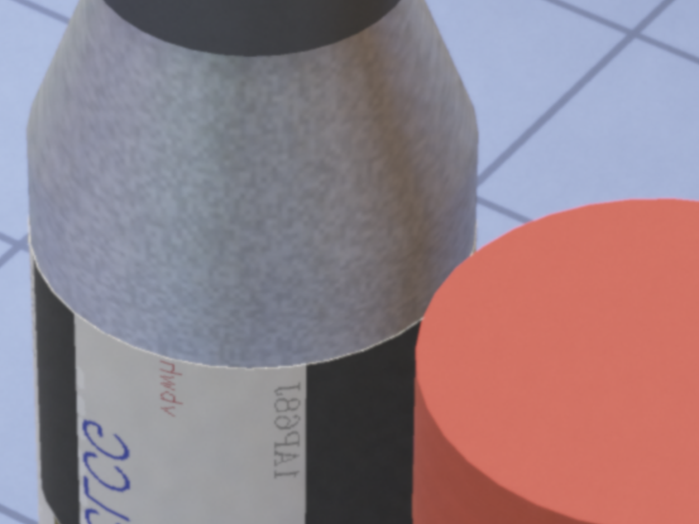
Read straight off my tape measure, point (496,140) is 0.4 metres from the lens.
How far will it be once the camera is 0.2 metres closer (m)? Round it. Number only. 0.2
